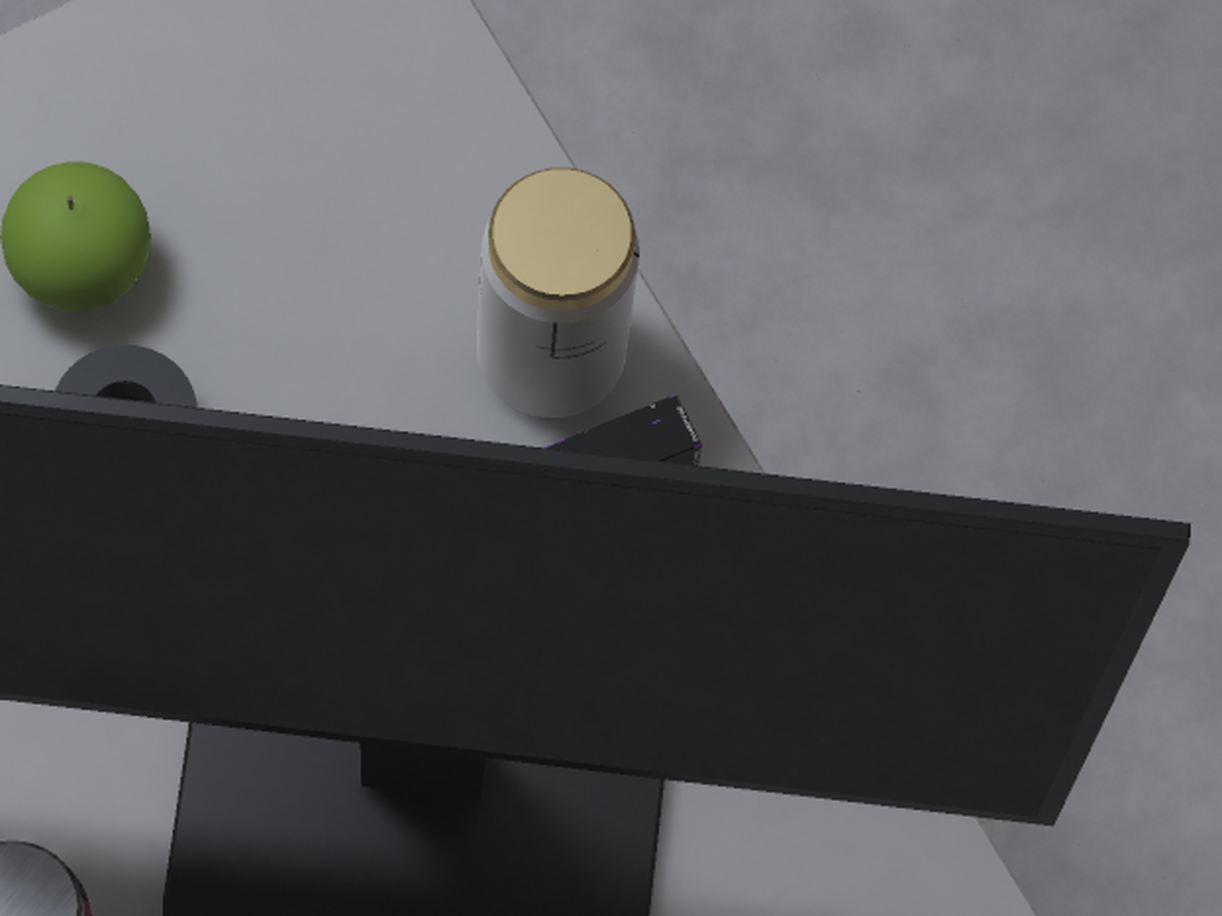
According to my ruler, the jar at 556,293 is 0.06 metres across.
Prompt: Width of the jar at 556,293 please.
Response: 0.06 metres

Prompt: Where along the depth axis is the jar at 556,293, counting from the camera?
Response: approximately 1.71 metres

